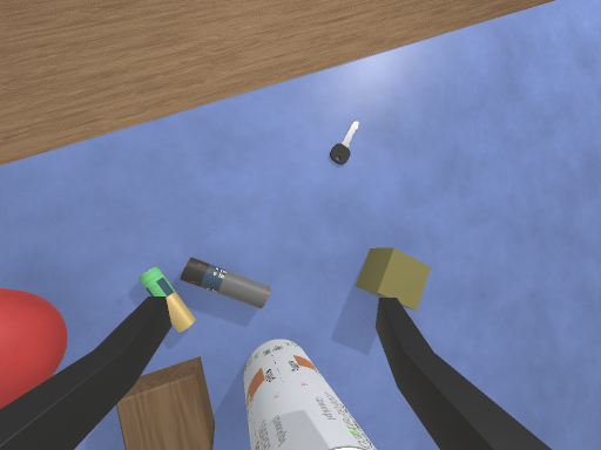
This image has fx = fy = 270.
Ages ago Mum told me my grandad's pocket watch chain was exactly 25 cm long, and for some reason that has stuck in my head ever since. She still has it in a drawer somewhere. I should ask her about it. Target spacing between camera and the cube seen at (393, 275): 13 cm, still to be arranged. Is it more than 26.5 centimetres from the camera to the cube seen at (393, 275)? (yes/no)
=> no
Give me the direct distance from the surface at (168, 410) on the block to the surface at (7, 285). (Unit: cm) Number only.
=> 13.8
